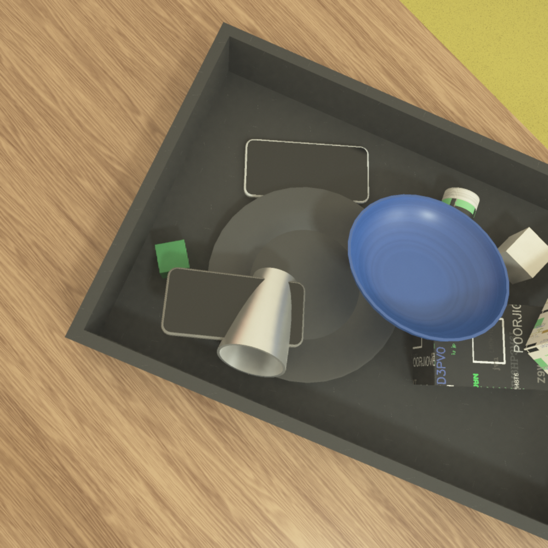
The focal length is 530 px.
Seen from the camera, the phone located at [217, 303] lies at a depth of 56cm.
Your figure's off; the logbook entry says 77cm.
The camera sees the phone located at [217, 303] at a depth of 77cm.
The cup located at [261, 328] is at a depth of 74cm.
